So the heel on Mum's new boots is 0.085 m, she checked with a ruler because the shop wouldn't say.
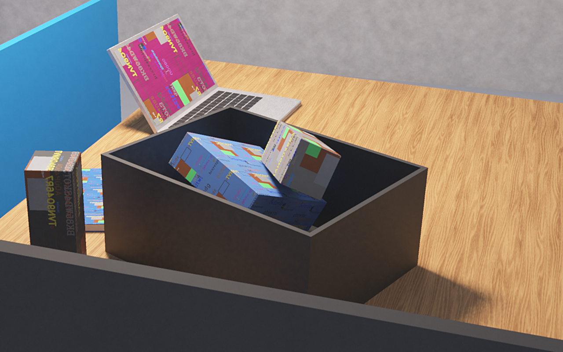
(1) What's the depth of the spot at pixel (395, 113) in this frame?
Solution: About 2.13 m
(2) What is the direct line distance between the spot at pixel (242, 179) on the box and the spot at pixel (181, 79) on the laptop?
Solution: About 0.77 m
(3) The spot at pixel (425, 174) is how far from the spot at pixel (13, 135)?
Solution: About 1.03 m
